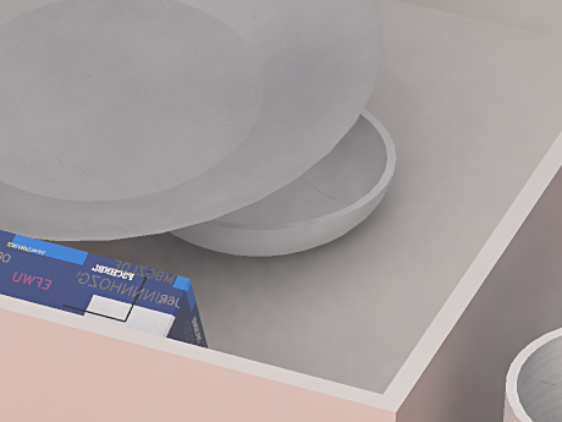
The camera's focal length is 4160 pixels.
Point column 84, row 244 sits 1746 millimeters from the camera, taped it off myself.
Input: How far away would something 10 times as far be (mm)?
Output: It works out to 17460 millimeters.
